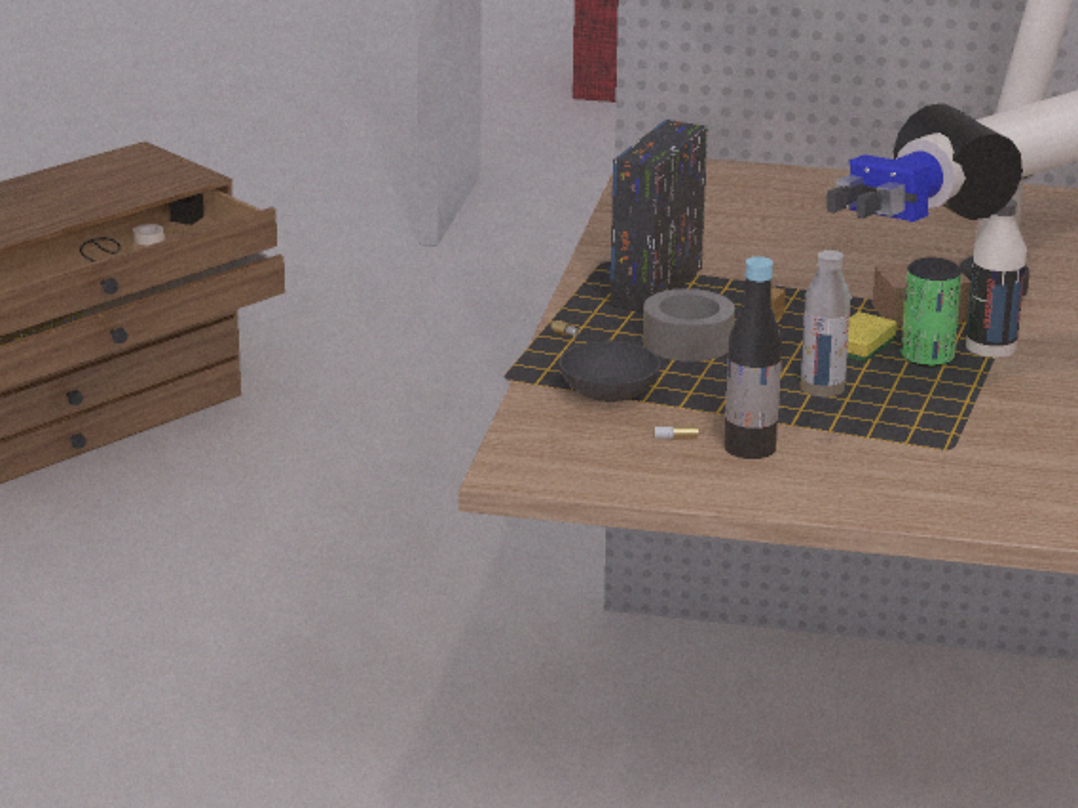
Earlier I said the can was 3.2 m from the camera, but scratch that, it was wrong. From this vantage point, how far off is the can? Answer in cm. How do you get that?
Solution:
True span ~ 6.4 cm
Opposite edges: (904, 309), (957, 314)
Span in pixels = sqrt((957 - 904)**2 + (314 - 309)**2) = 53 px
Focal length ~ 2570 px
Depth = focal length * true span / span in pixels = 2570 * 6.4 / 53 = 310.3 cm
